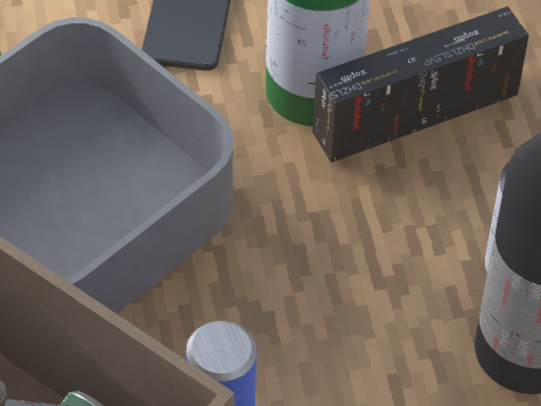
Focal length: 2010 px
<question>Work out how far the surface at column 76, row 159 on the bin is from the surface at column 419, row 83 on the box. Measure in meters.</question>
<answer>0.31</answer>
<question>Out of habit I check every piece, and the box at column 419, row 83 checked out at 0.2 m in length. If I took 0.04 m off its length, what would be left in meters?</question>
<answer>0.16</answer>
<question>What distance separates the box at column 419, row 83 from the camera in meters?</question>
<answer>1.75</answer>
